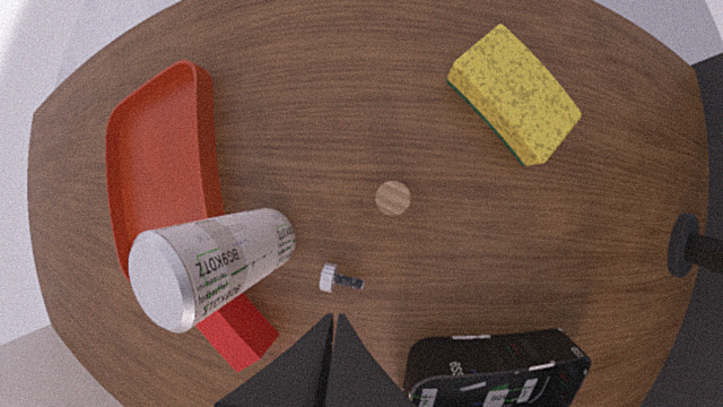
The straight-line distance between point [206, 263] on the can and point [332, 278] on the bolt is 4.3 in.
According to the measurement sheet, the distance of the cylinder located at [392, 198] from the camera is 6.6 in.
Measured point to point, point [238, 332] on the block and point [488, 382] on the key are 9.7 in apart.
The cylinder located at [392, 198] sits 6.6 in from the camera.
